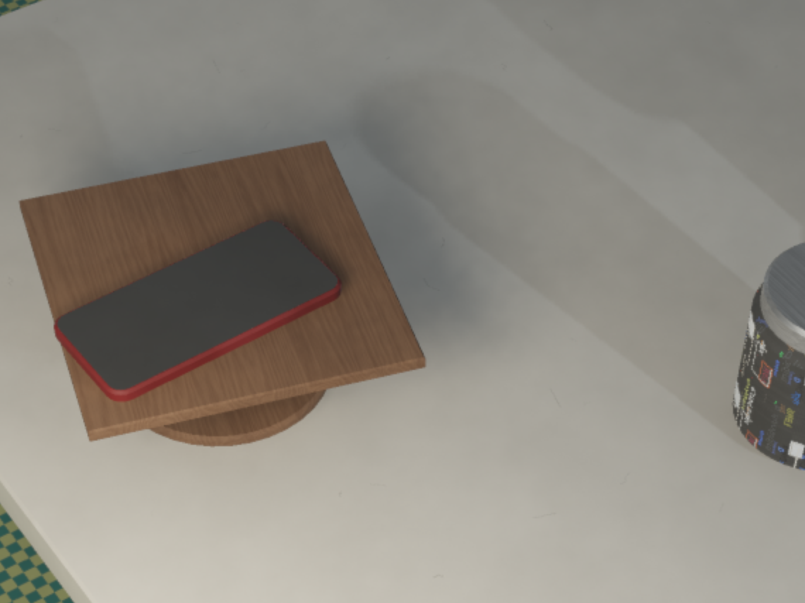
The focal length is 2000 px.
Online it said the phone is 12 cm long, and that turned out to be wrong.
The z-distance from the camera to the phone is 104.8 cm.
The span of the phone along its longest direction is 14.3 cm.
